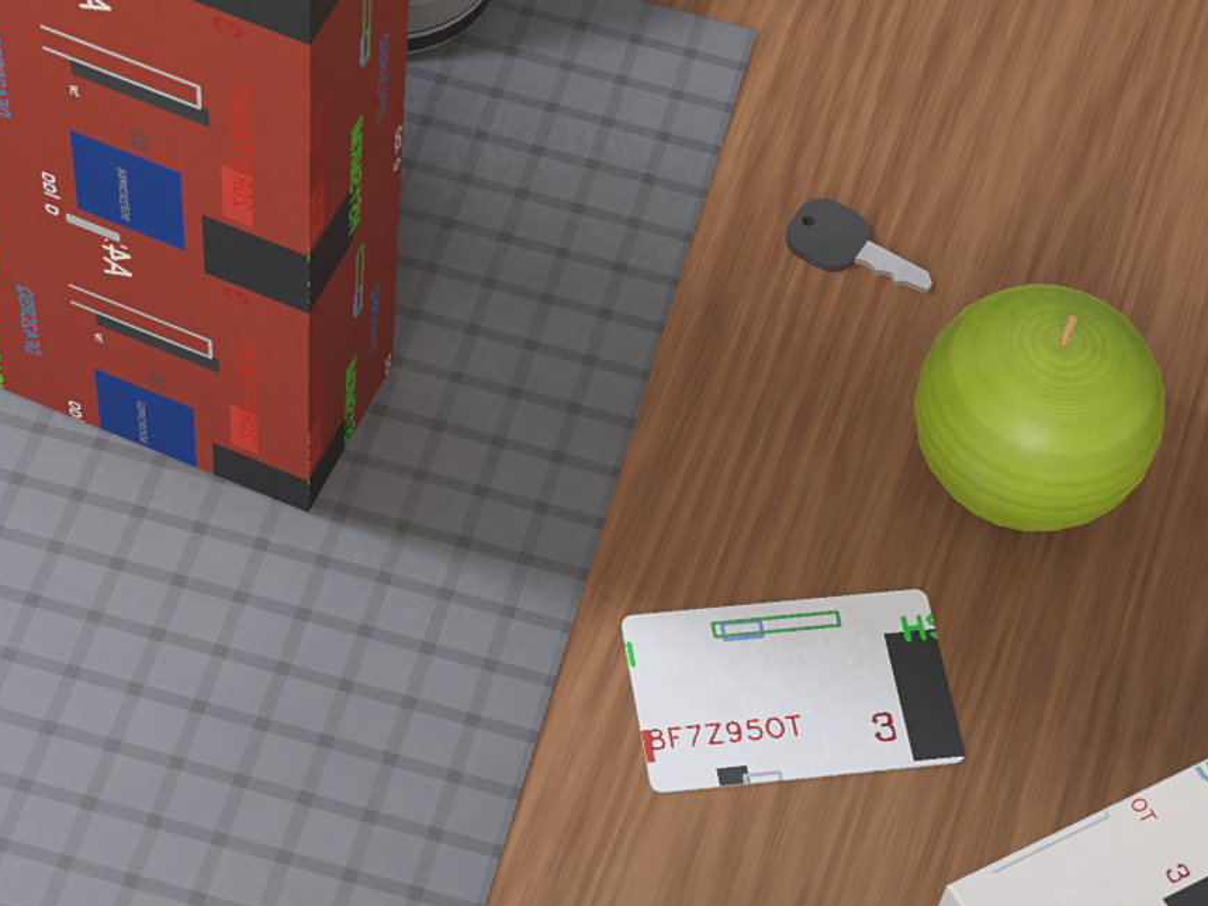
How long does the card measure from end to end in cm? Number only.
8.6
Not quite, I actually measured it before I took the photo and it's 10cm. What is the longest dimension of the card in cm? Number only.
10
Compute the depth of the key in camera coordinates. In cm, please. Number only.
101.4
